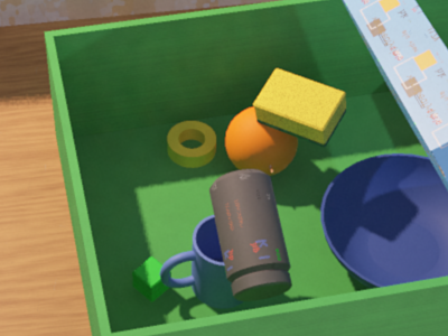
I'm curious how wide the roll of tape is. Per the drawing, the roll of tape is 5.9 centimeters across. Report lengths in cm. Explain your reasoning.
Physical size = 5.9 cm (your figure)
No estimate is needed, so the answer is 5.9 cm.
